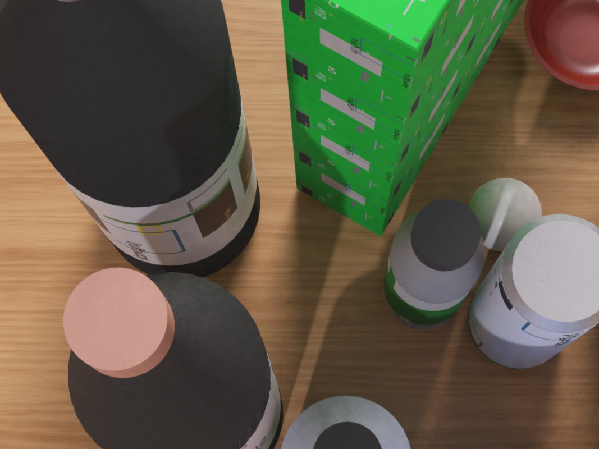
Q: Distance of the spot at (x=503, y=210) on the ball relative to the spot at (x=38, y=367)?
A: roughly 26.3 cm
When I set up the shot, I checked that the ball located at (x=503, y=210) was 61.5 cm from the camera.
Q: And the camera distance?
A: Depth: 61.5 cm.
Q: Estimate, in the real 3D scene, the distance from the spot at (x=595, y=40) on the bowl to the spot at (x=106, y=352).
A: Straight line: 43 cm.
